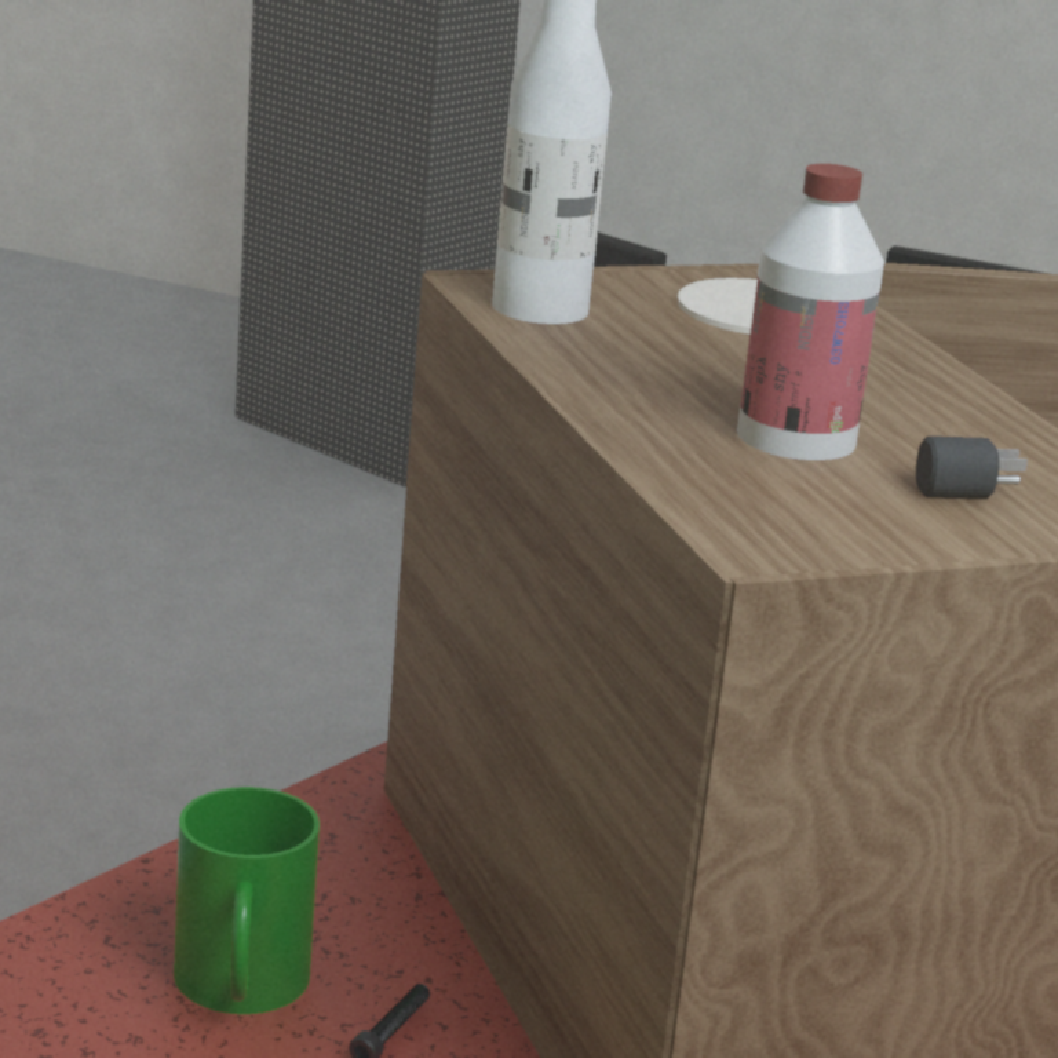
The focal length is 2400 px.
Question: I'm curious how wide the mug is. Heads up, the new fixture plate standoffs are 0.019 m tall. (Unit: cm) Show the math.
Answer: Depth ≈ 141.9 cm
Endpoints: (176, 897), (315, 902)
Size in the image = √((315 − 176)² + (902 − 897)²) = 139 px
Real size = depth × size in the image ÷ focal length = 141.9 × 139 ÷ 2400 = 8.2 cm
